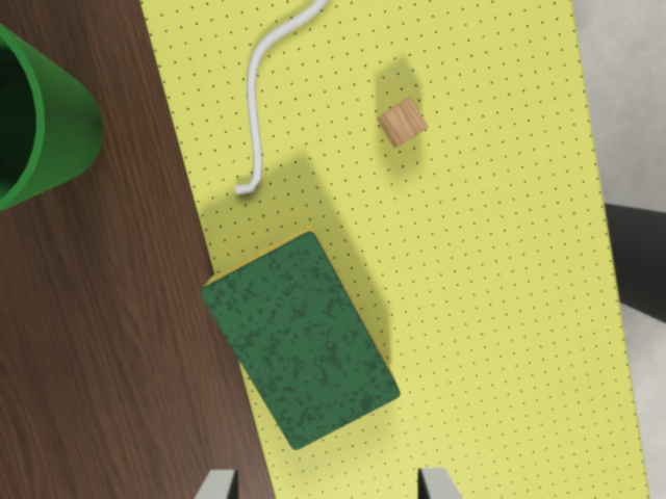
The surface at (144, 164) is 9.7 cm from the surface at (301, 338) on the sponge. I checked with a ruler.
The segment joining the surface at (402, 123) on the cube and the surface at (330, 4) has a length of 5.7 cm.
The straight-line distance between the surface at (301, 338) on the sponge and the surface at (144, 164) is 9.7 cm.
